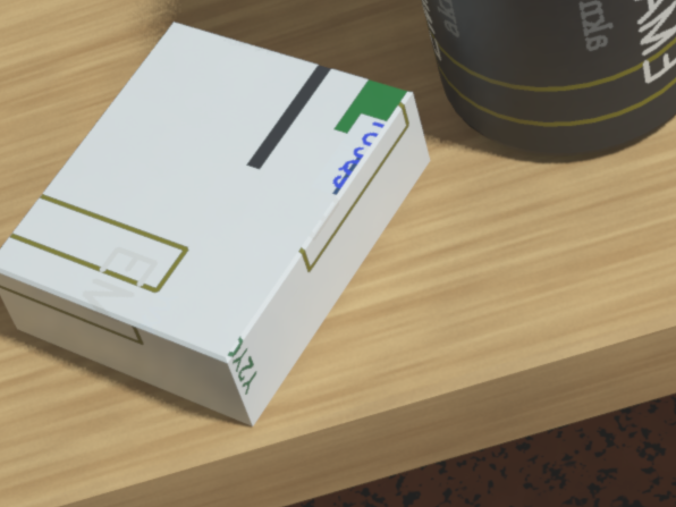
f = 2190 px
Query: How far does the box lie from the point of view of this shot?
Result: Roughly 511 mm.
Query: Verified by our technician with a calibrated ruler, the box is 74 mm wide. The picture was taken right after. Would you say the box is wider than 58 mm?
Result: yes
